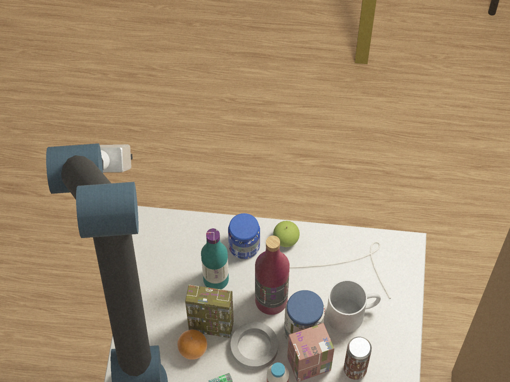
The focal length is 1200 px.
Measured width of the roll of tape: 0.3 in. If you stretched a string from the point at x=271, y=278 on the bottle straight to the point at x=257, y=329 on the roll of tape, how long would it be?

0.6 feet.

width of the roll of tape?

I think there's been a mix-up: it looks like 0.3 feet, not 0.3 in.

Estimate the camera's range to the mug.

9.1 feet.

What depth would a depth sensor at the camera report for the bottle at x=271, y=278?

8.5 feet.

